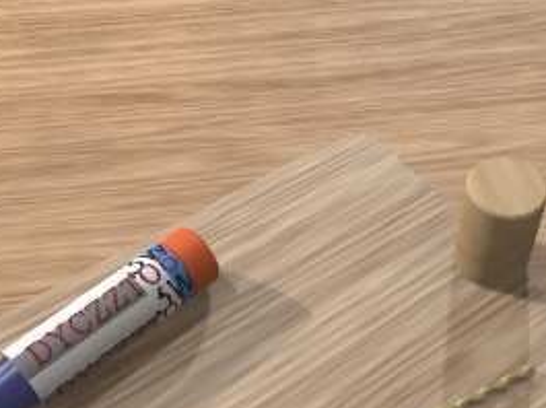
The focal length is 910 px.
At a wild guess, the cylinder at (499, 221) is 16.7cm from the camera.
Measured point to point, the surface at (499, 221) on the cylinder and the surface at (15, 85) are 18.5cm apart.
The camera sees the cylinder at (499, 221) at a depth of 24.6cm.
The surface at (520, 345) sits 25.7cm from the camera.
